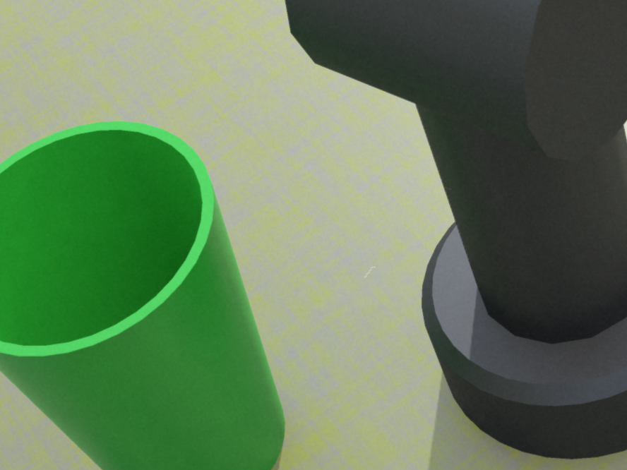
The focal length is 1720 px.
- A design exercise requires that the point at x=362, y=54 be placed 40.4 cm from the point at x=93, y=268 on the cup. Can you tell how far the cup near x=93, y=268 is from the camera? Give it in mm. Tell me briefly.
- The depth is 488 mm.
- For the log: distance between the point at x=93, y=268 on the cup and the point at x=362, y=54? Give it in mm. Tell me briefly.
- 139 mm
